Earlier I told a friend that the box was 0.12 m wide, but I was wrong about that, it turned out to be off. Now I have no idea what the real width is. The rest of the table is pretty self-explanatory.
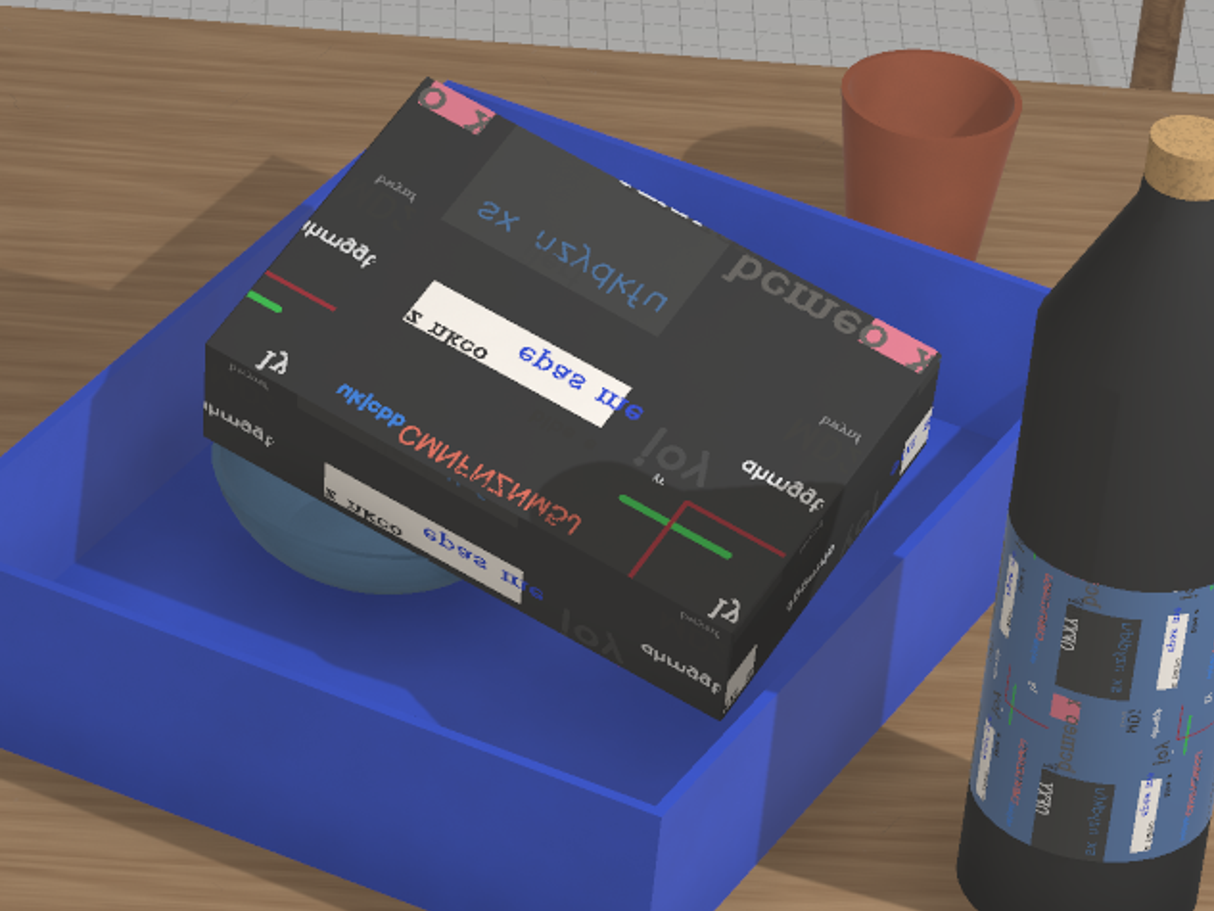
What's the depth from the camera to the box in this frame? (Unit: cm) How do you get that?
Real size ≈ 16.0 cm
Edges: (463, 577), (668, 207)
Size in pixels = √((668 − 463)² + (577 − 207)²) = 423 px
Focal length ≈ 7220 px
Distance = focal length × real size / size in pixels = 7220 × 16.0 / 423 = 273.1 cm
